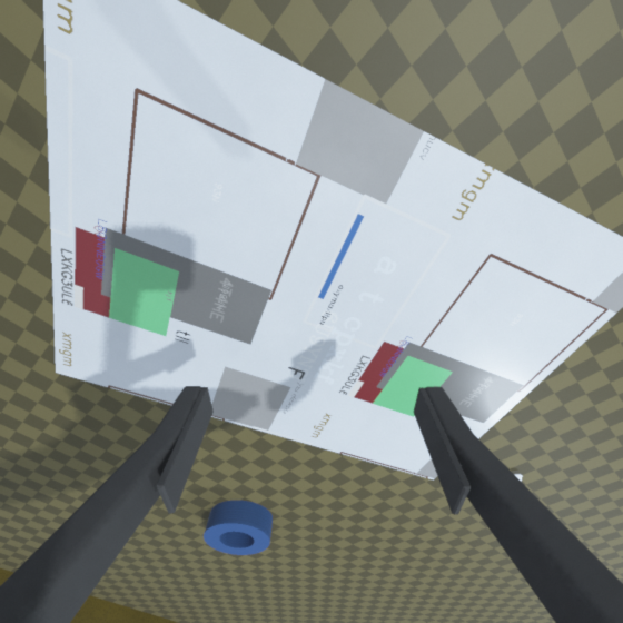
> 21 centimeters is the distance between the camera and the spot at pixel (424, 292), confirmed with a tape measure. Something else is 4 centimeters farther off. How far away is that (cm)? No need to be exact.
25 centimeters
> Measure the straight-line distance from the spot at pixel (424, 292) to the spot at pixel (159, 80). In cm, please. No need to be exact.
About 20 centimeters
